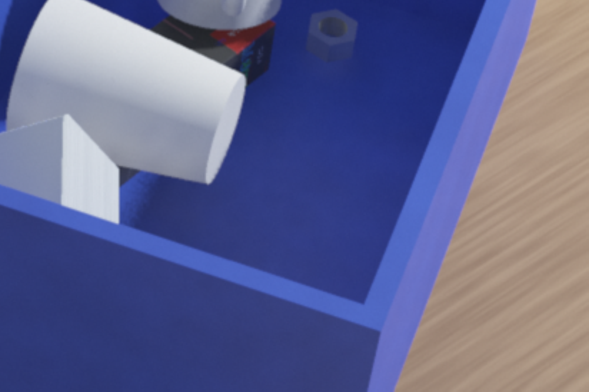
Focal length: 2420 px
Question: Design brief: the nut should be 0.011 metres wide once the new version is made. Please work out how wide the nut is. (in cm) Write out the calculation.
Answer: Distance ≈ 133.2 cm
Edge pixels: (310, 32), (353, 40)
Apparent size = sqrt((353 - 310)^2 + (40 - 32)^2) = 44 px
Real size = distance * apparent size / focal length = 133.2 * 44 / 2420 = 2.4 cm
